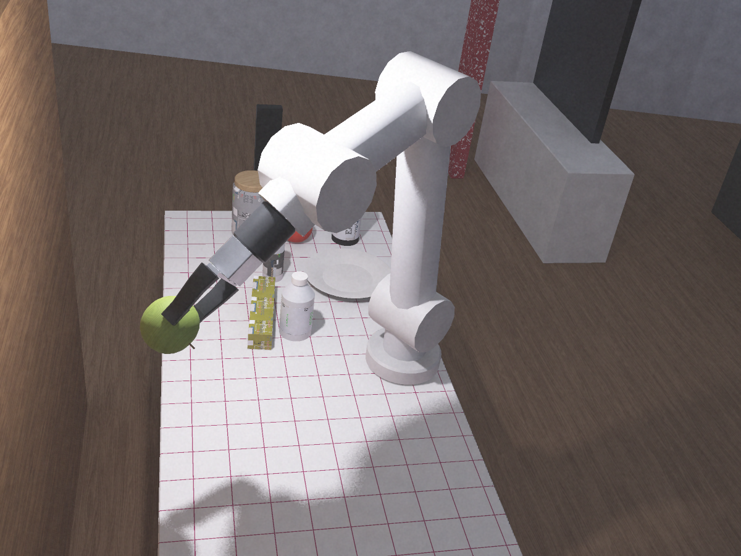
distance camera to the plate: 178 cm
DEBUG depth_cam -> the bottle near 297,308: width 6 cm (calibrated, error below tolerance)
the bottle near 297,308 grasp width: 6 cm
